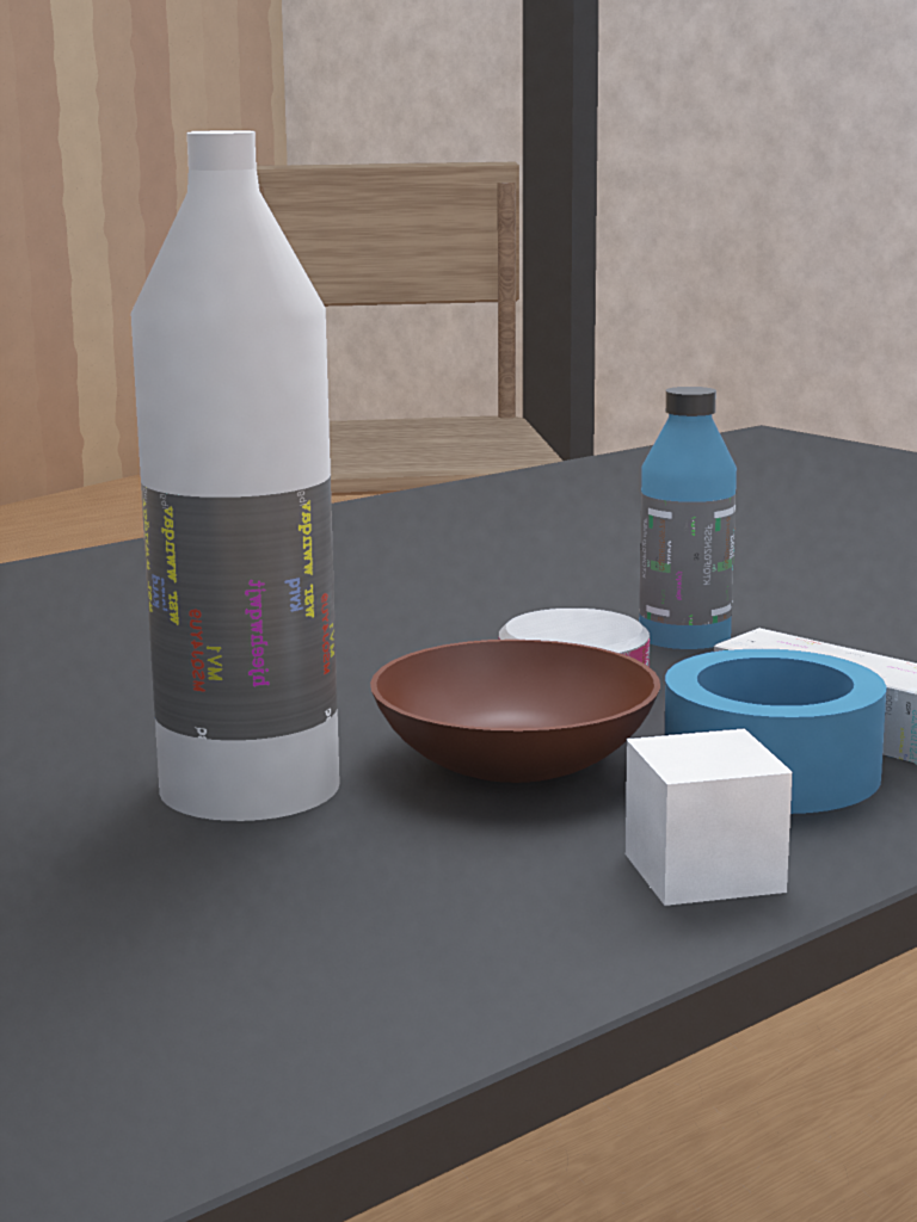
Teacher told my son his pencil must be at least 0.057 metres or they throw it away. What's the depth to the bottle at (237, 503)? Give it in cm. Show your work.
Real size ≈ 31.2 cm
Edges: (222, 132), (244, 820)
Size in pixels = √((244 − 222)² + (820 − 132)²) = 688 px
Focal length ≈ 1820 px
Depth = focal length × real size ÷ size in pixels = 1820 × 31.2 ÷ 688 = 82.5 cm
